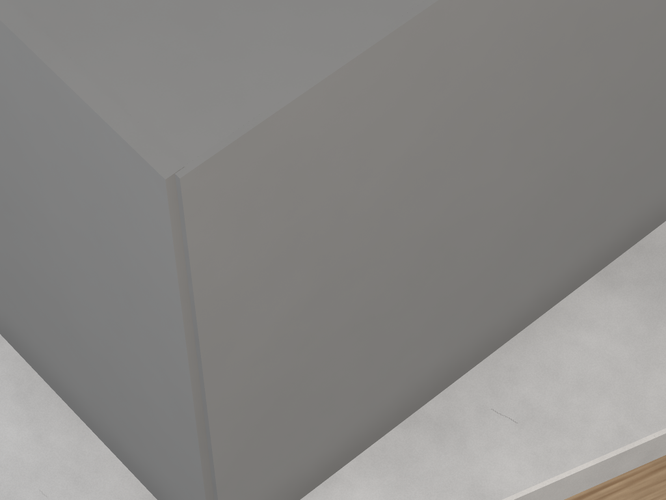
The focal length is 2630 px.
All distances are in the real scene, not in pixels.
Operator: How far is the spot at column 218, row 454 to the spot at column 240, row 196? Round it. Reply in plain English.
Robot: My estimate is 20cm.
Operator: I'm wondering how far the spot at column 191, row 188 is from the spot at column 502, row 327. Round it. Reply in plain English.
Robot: 38cm or so.
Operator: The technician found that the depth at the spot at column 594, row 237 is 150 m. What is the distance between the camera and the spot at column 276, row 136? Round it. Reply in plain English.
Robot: The spot at column 276, row 136 sits about 119cm away.
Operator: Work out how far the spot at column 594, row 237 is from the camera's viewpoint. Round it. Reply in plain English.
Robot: I think there's been a mix-up: it looks like 151cm, not 150 m.
